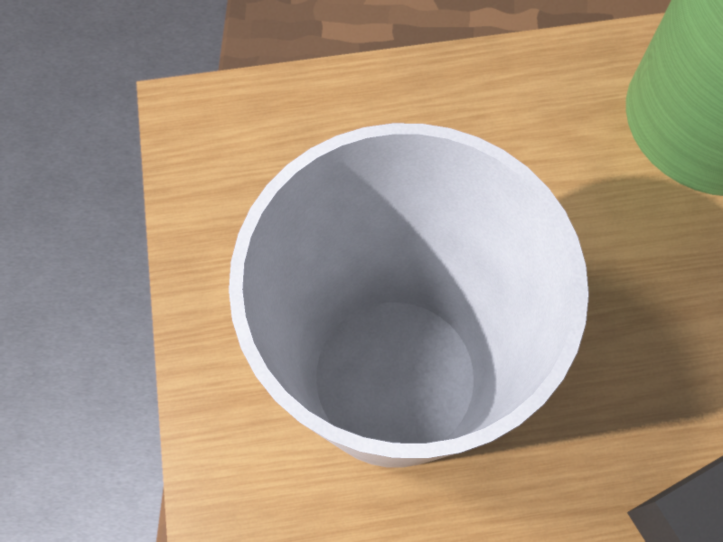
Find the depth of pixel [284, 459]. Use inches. 10.5 inches.
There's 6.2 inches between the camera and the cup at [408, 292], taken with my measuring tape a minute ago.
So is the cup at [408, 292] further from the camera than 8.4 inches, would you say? No.
